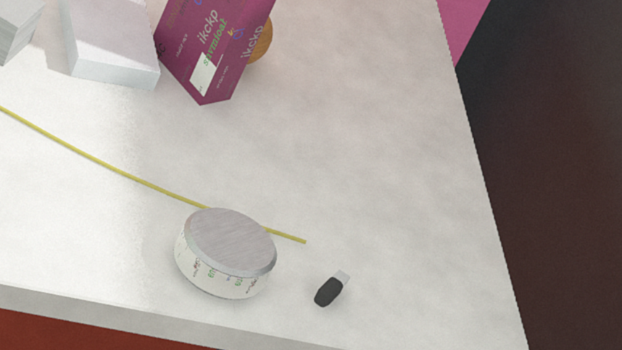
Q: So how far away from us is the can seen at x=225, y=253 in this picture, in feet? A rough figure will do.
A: 7 ft
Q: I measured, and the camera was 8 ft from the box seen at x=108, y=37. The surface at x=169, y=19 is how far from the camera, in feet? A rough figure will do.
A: 8 ft
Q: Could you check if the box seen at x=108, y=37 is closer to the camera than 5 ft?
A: no
